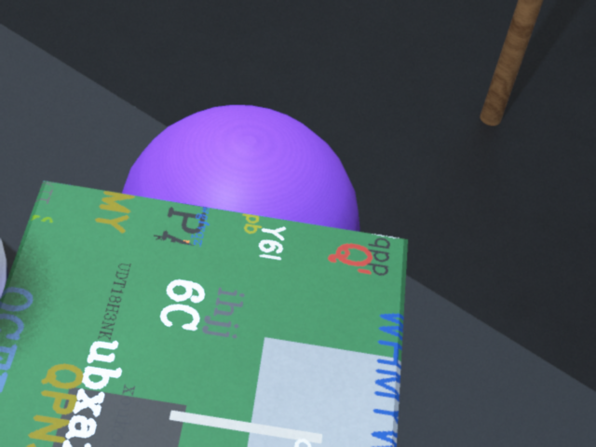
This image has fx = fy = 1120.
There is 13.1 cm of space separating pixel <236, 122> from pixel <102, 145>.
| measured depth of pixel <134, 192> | 40.4 cm |
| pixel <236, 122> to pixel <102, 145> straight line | 13.1 cm |
